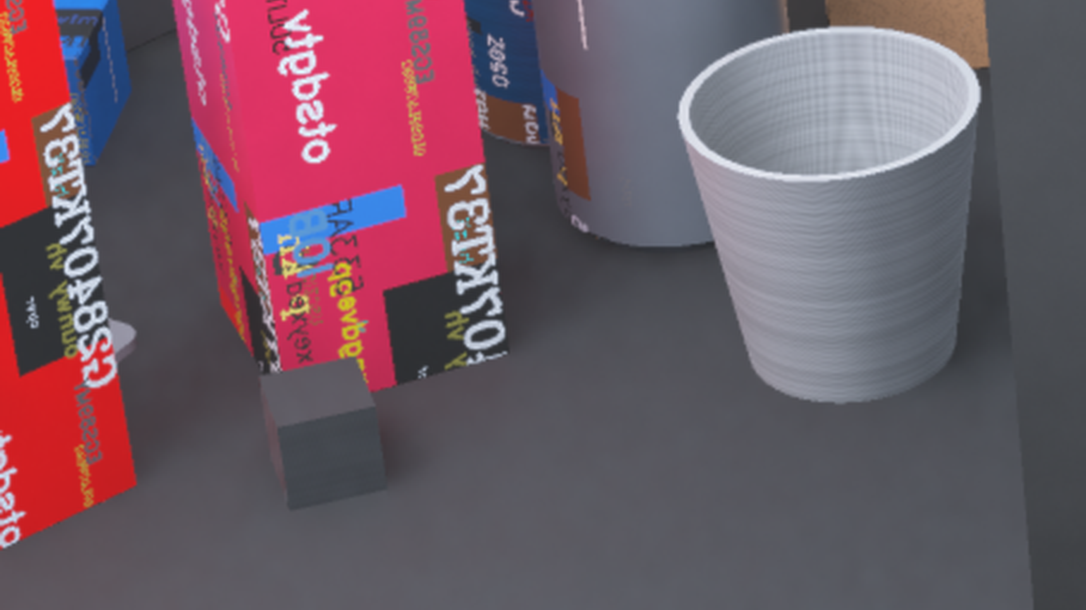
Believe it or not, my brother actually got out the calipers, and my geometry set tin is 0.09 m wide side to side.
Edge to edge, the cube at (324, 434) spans 0.03 m.
